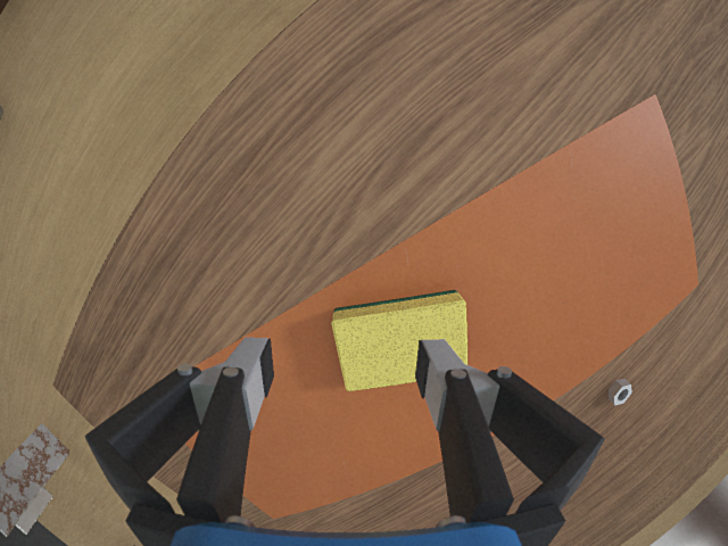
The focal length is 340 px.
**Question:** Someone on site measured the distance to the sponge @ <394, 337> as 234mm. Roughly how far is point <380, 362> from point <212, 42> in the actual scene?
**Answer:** 965mm

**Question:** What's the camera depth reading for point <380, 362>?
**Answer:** 240mm

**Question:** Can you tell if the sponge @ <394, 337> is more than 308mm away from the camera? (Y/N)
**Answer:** N

